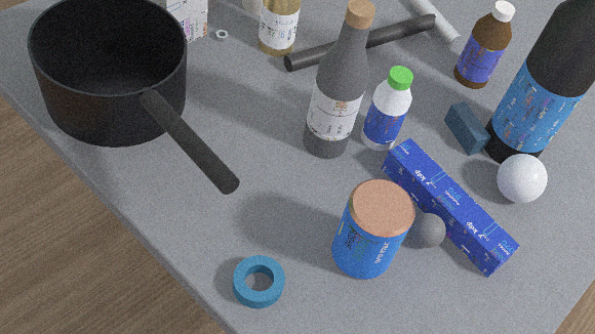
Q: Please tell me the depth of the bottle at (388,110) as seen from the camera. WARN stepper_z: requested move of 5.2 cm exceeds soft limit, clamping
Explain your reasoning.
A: Actual span ≈ 4.6 cm
Opposite edges: (372, 102), (406, 114)
Span in the image = sqrt((406 - 372)^2 + (114 - 102)^2) = 36 px
Focal length ≈ 630 px
Distance from the camera = focal length * actual span / span in the image = 630 * 4.6 / 36 = 80.5 cm
